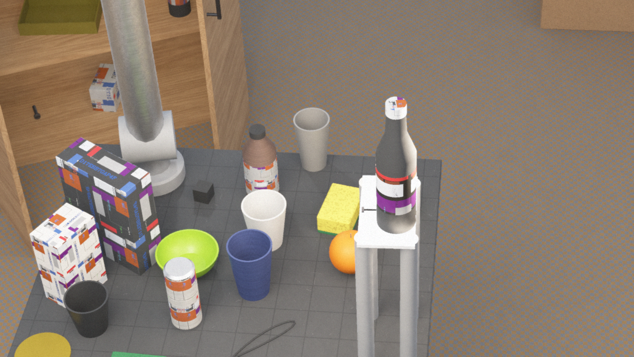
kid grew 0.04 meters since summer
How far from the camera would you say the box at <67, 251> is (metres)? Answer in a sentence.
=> It's 2.29 meters away.
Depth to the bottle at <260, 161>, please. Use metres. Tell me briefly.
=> Maybe 2.47 meters.
